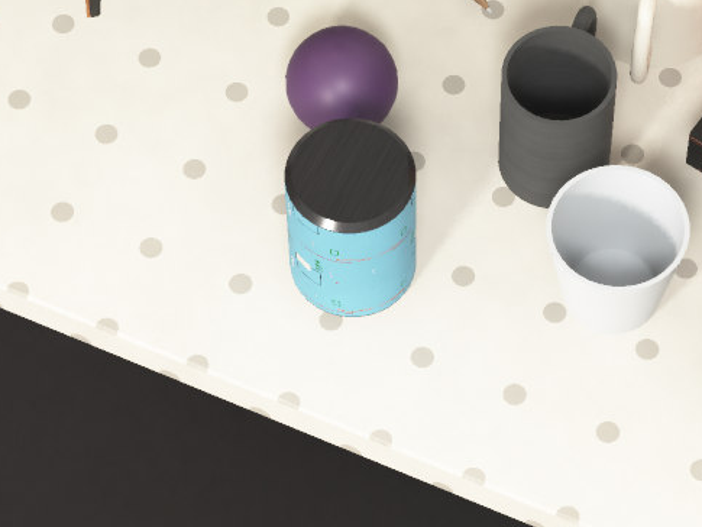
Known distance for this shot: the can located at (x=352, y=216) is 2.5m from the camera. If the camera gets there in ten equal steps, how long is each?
0.25m
